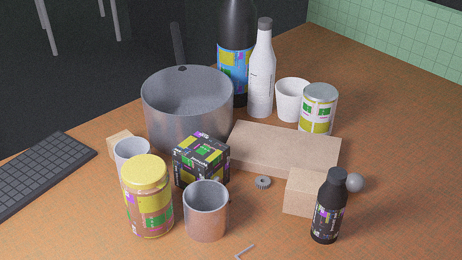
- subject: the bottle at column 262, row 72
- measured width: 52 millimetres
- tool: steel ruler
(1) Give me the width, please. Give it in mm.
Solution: 52 millimetres
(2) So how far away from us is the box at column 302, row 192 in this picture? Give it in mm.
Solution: ~733 millimetres
